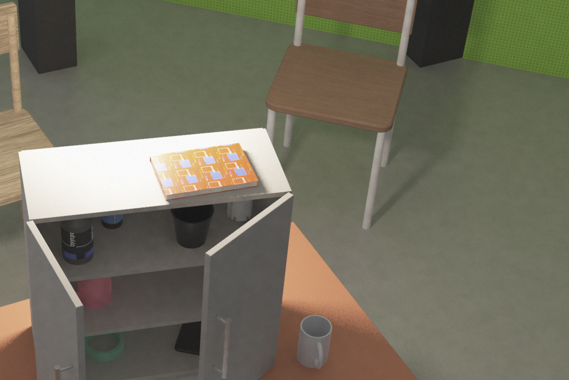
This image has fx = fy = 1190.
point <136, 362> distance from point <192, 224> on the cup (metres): 0.4
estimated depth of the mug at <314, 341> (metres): 2.7
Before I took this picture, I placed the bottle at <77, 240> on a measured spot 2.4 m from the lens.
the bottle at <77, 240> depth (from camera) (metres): 2.4
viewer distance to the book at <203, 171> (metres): 2.4
